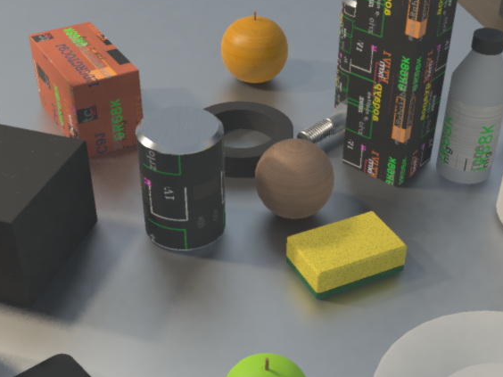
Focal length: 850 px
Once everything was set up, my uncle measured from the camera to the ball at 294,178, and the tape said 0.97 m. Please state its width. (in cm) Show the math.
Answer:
Distance from the camera = 97.0 cm (your figure)
Opposite edges: (255, 178), (333, 178)
Apparent span = 333 - 255 = 78 px
Actual span = distance from the camera · apparent span / focal length = 97.0 · 78 / 850 = 8.9 cm
